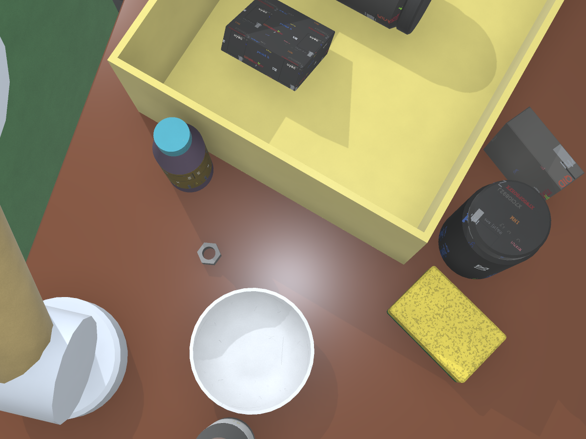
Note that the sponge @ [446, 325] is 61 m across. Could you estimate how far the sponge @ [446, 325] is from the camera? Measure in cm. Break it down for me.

61 m can't be right, so I'll go by the picture.
Actual span ≈ 6.1 cm
Opposite edges: (422, 349), (470, 301)
Span in pixels = √((470 - 422)² + (349 - 301)²) = 68 px
Focal length ≈ 700 px
Depth = focal length · actual span / span in pixels = 700 · 6.1 / 68 = 62.8 cm
